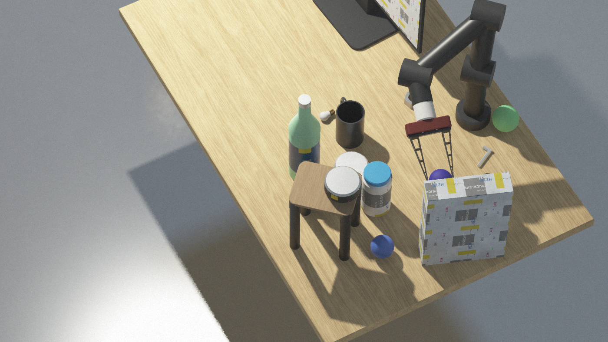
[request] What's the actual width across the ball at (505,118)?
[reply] 0.2 feet
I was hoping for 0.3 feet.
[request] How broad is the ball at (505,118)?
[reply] 0.2 feet
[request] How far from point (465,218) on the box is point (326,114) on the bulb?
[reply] 1.8 feet
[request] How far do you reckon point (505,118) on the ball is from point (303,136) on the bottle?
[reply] 1.7 feet
